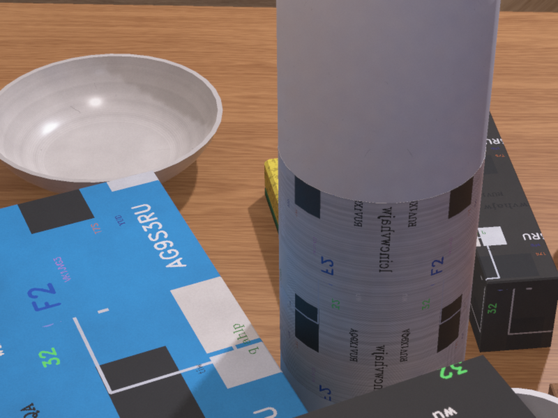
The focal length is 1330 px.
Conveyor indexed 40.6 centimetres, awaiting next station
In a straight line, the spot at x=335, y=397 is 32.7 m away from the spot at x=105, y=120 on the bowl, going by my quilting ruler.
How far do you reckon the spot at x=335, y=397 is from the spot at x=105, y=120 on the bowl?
Roughly 32.7 centimetres. The 32.7 m figure must have the wrong number or unit.
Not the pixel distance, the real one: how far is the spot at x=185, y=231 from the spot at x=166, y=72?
Around 22 centimetres, point to point.
